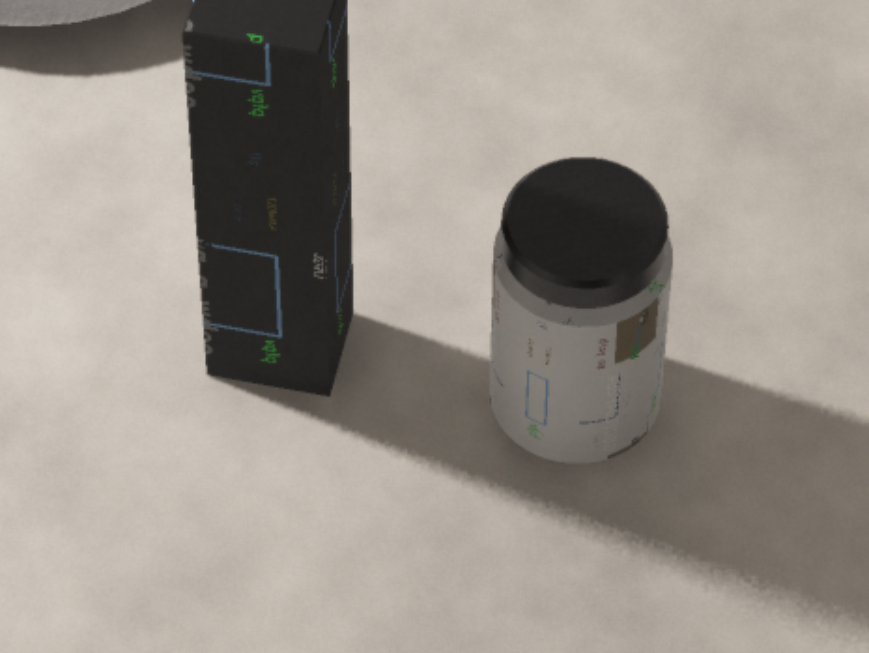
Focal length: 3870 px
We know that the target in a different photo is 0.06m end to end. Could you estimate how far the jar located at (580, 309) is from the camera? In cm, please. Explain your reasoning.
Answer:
Physical size ~ 5.9 cm
Opposite edges: (493, 306), (668, 314)
Apparent size = sqrt((668 - 493)**2 + (314 - 306)**2) = 175 px
Distance = focal length * physical size / apparent size = 3870 * 5.9 / 175 = 130.5 cm
